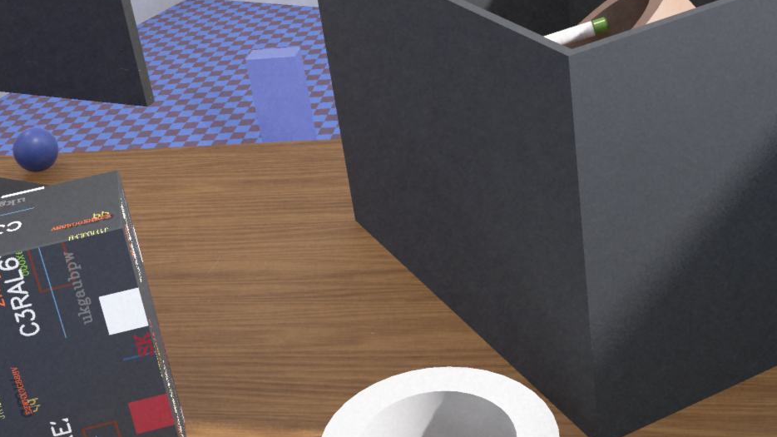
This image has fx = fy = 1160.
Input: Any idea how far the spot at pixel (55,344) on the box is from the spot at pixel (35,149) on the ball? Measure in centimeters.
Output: 46.6 cm
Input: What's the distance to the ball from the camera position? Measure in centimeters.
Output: 101 cm
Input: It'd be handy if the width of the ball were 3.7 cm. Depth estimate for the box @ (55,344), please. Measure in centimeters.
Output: 56.7 cm
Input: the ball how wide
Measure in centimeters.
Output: 3.8 cm
